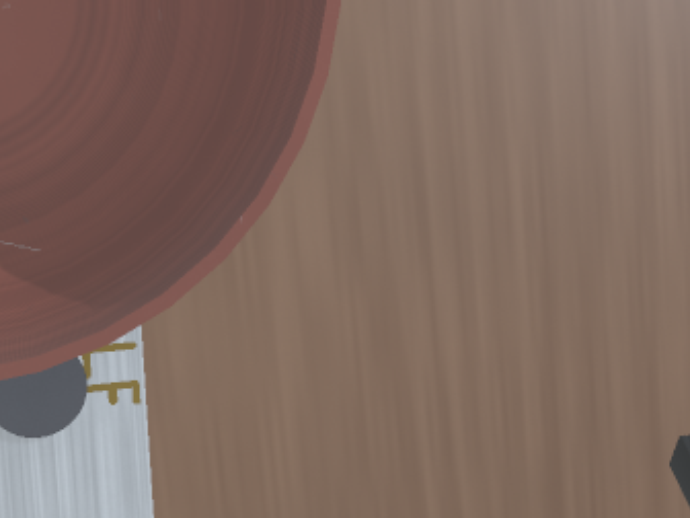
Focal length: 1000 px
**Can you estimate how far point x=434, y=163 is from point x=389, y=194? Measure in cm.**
1.5 cm.

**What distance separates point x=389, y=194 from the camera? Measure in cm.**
26.6 cm.

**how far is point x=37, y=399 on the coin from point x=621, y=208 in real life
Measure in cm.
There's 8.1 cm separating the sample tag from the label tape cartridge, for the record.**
16.8 cm.

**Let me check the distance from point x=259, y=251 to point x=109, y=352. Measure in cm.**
4.6 cm.

